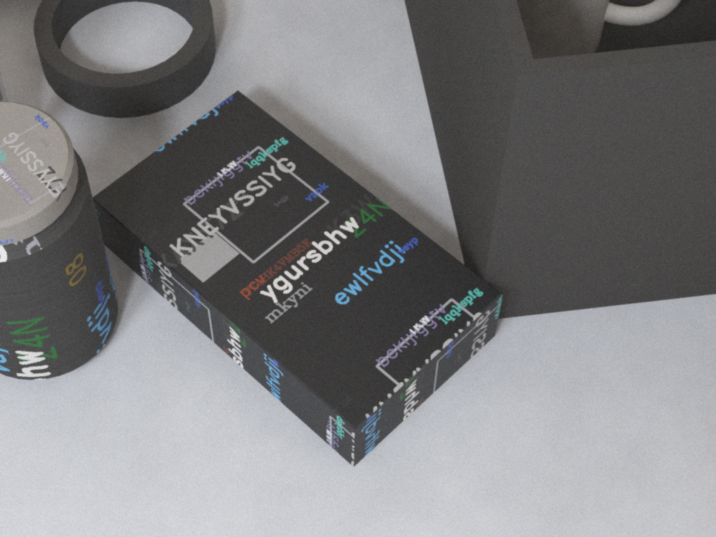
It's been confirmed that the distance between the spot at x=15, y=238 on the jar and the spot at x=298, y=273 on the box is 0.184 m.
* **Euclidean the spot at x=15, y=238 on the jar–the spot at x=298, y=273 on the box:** 0.184 m.
